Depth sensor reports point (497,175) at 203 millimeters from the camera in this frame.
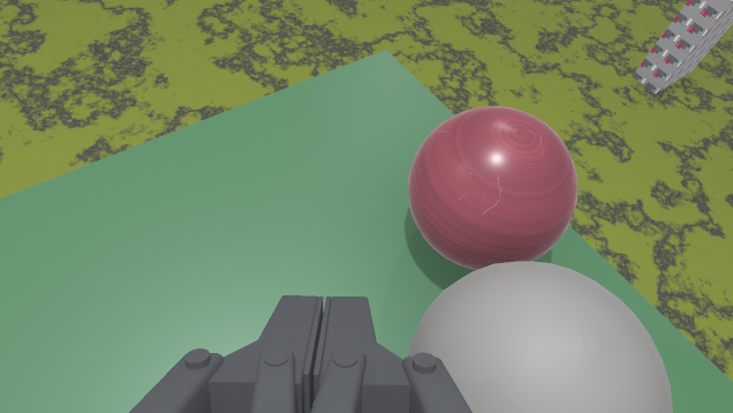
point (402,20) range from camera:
2479 millimeters
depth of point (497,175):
203 millimeters
